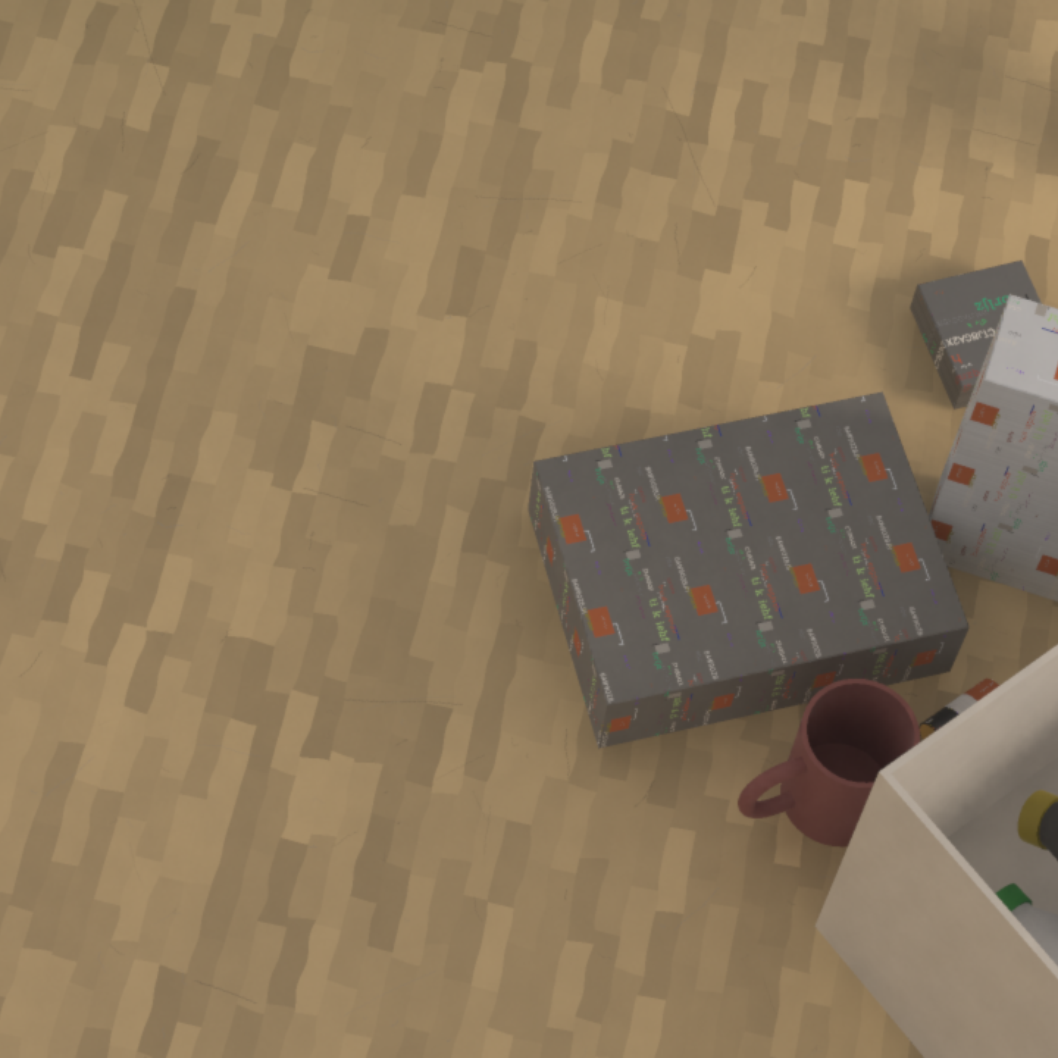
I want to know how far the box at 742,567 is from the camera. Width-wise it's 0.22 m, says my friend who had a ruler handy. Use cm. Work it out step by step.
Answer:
Physical size = 22.0 cm (as stated)
Edge pixels: (558, 606), (931, 525)
Size in the image = sqrt((931 - 558)^2 + (606 - 525)^2) = 382 px
Focal length ≈ 2880 px
Depth = focal length * physical size / size in the image = 2880 * 22.0 / 382 = 165.9 cm
